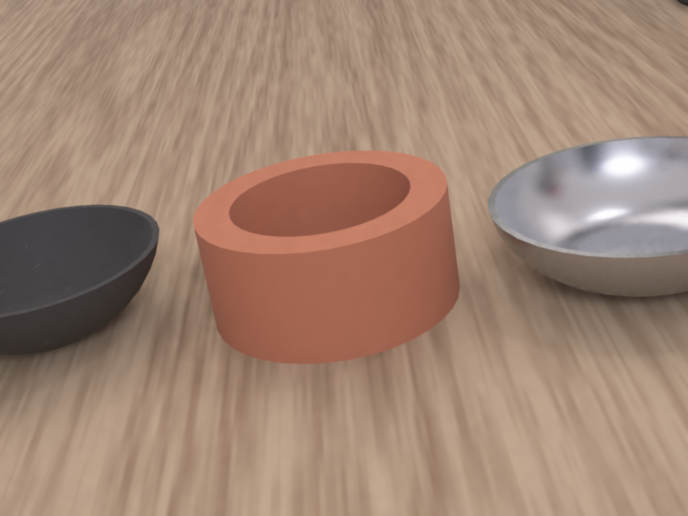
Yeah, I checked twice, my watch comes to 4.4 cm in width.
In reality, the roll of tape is 10.2 cm wide.
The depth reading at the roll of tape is 41.8 cm.
